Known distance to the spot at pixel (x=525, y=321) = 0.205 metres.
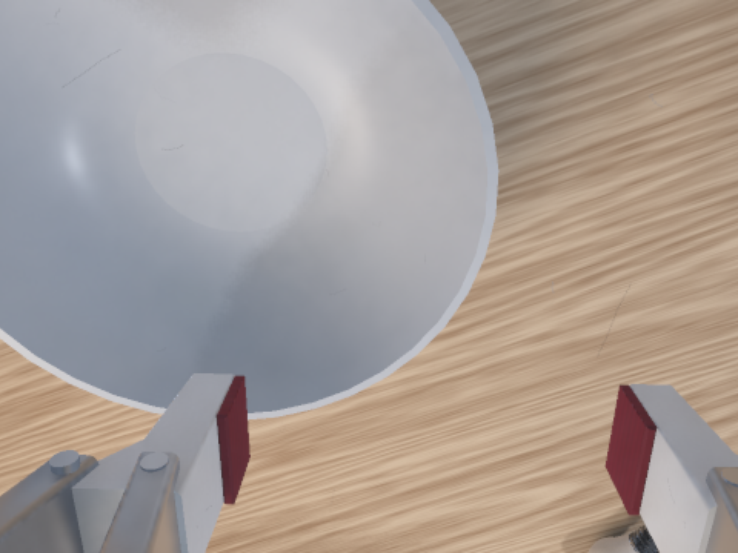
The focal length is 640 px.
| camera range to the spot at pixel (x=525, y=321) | 0.205 metres |
